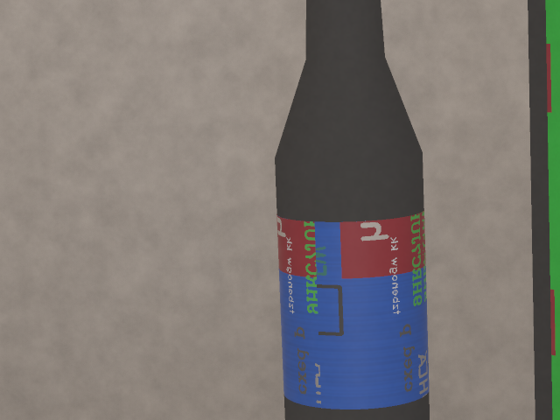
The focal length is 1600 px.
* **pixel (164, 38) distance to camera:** 293 centimeters
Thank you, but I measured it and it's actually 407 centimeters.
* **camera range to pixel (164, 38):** 407 centimeters
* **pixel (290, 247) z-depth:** 89 centimeters
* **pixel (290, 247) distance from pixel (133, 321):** 334 centimeters
